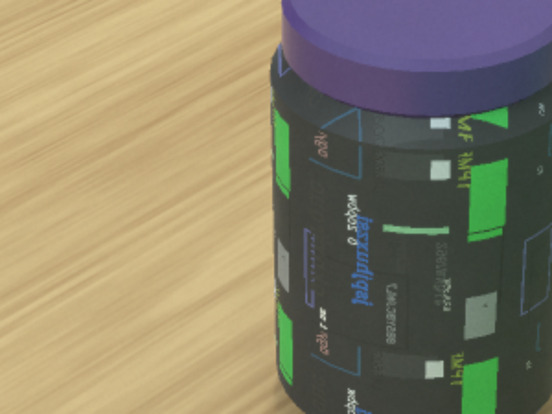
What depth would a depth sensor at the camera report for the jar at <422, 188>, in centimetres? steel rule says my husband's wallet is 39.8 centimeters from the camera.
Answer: 48.4 centimeters.
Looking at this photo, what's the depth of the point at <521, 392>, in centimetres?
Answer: 52.7 centimeters.
